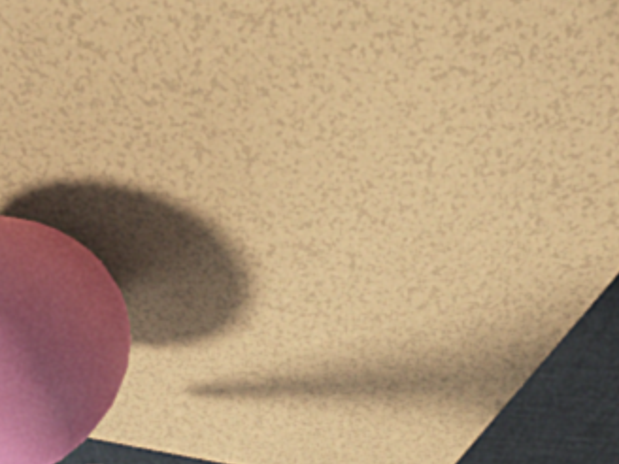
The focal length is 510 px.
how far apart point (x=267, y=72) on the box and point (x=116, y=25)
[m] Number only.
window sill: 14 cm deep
0.025

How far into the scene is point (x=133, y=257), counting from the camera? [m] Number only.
0.111

